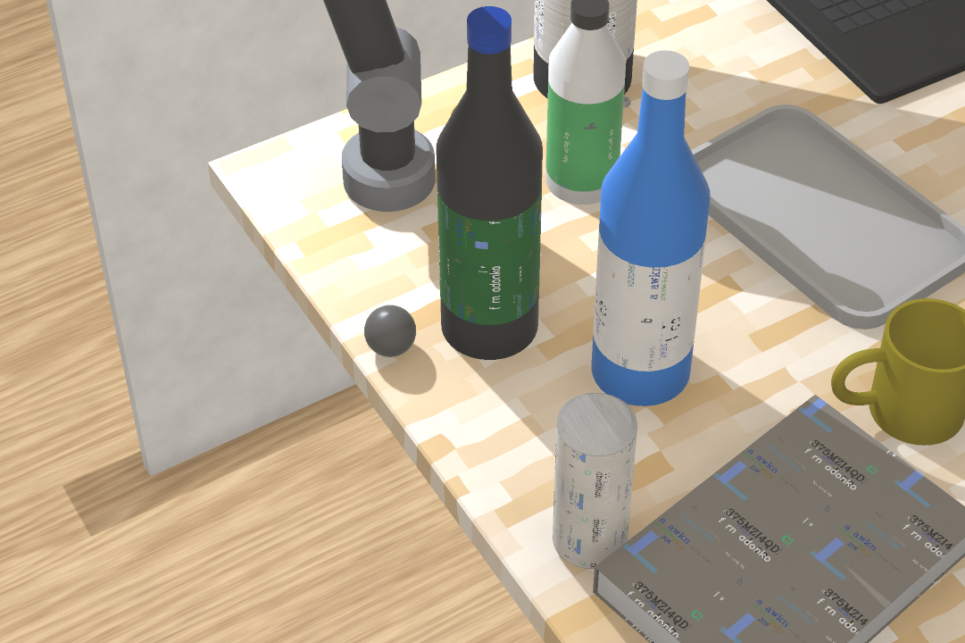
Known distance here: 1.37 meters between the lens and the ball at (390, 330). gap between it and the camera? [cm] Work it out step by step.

Depth ≈ 137.0 cm, as given
There's nothing to calculate: the depth is 137.0 cm.
